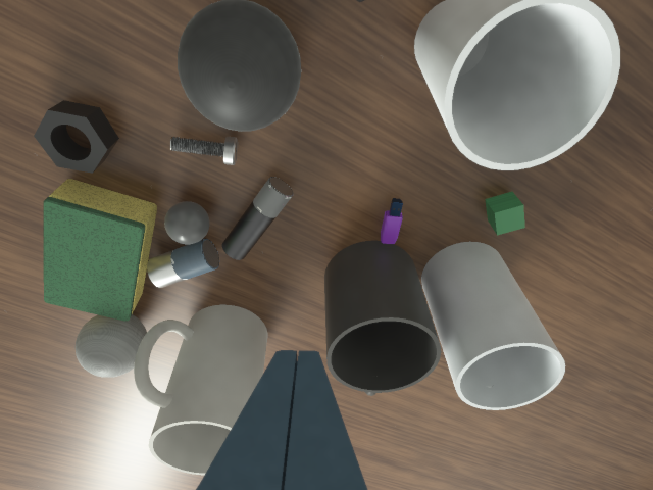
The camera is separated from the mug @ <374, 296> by 28.5 centimetres.
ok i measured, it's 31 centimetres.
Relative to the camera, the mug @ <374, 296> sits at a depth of 31 centimetres.
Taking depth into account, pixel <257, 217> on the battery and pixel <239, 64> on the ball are 13.3 centimetres apart.
